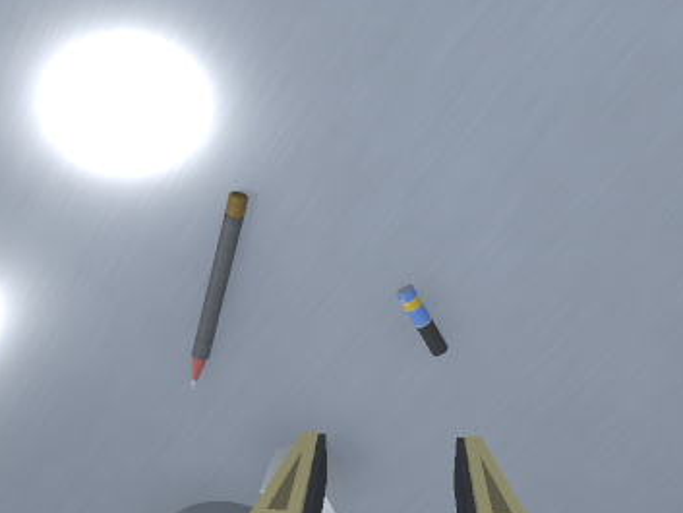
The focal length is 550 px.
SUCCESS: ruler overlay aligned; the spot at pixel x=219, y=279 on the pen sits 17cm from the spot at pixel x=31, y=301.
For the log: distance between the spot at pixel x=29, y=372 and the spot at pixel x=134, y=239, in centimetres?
17
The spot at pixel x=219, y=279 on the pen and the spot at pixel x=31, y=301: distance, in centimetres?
17
